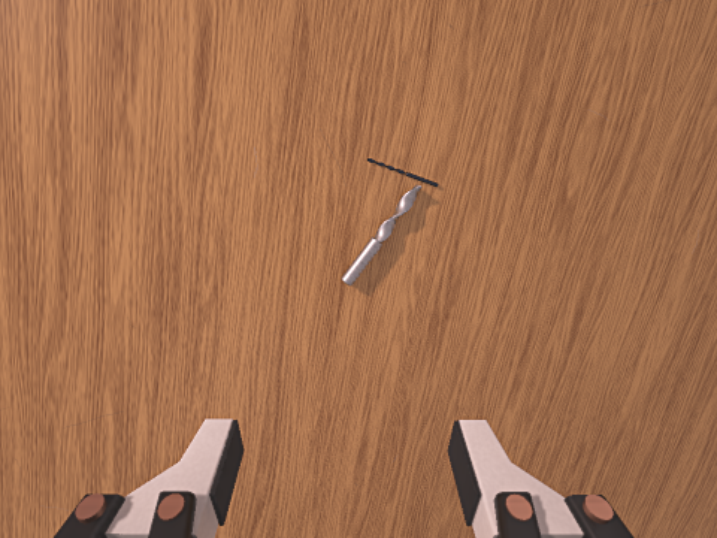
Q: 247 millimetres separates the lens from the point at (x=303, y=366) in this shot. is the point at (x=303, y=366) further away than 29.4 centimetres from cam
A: Nope
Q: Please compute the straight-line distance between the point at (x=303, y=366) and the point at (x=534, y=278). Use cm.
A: 17.2
